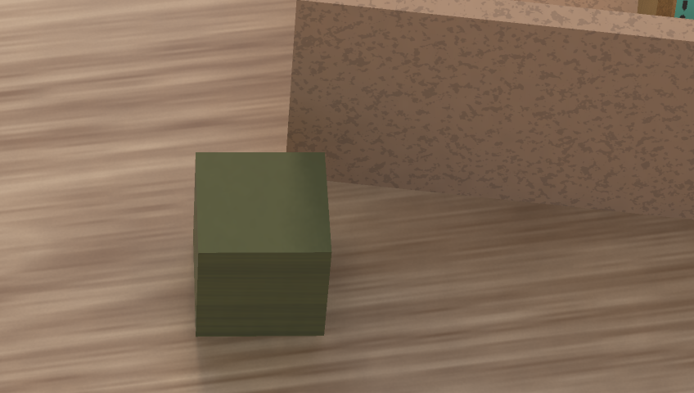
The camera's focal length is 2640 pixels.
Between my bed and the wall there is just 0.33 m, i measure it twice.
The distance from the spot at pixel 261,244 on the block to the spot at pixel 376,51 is 0.07 m.
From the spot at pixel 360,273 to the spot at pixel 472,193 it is 0.05 m.
